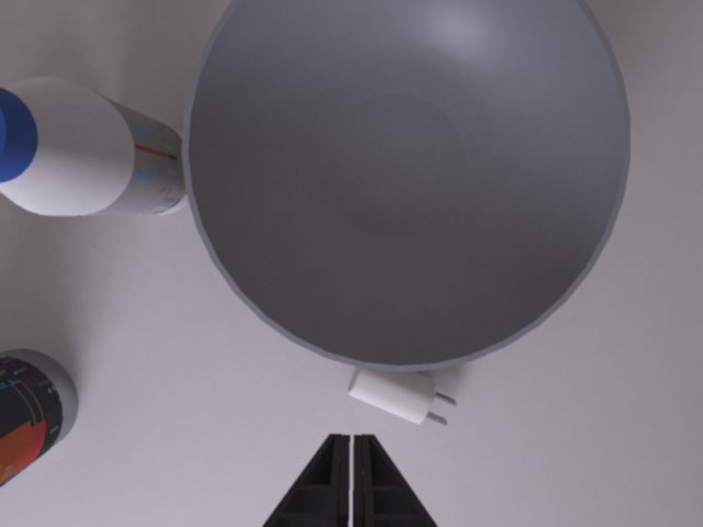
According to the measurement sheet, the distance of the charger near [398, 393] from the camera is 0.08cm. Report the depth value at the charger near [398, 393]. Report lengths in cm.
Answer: That 0.08cm doesn't fit this picture. I'd estimate 25.1cm.
